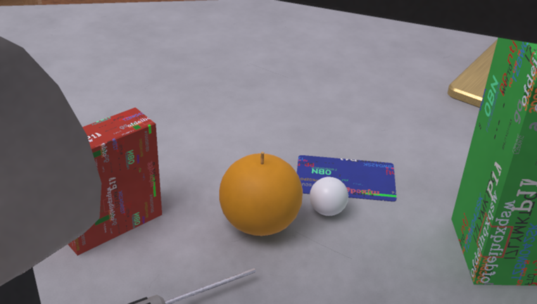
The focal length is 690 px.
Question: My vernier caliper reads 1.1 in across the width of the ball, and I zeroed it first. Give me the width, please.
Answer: 1.1 in

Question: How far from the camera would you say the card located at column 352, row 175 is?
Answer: 22.1 in

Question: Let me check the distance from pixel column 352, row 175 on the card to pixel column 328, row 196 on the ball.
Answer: 2.6 in

